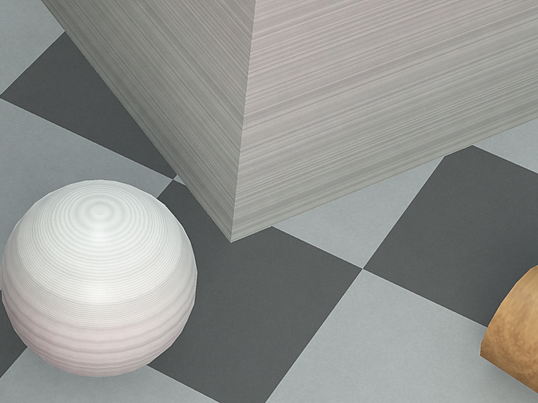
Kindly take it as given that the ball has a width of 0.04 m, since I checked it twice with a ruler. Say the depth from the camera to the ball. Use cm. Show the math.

True size = 4.0 cm, as given
Opposite edges: (10, 234), (186, 322)
Apparent size = √((186 - 10)² + (322 - 234)²) = 197 px
Focal length ≈ 1750 px
Distance = focal length · true size / apparent size = 1750 · 4.0 / 197 = 35.5 cm
